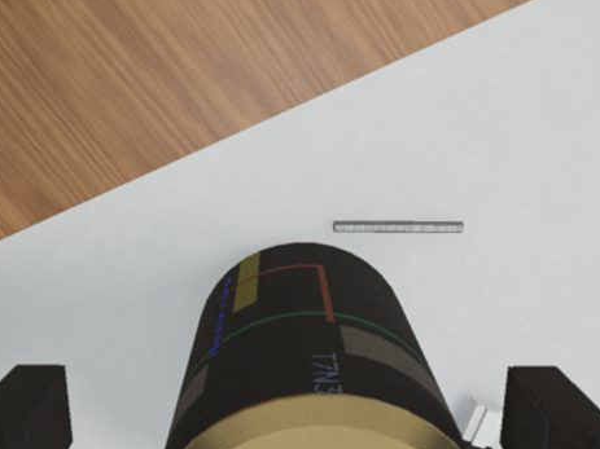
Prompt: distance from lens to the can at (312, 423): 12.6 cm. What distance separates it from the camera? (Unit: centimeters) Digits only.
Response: 12.6

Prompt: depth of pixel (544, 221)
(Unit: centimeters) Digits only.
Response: 23.2

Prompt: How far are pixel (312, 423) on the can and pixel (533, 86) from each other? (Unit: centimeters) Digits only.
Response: 14.4

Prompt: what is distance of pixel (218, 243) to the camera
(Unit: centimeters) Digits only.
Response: 23

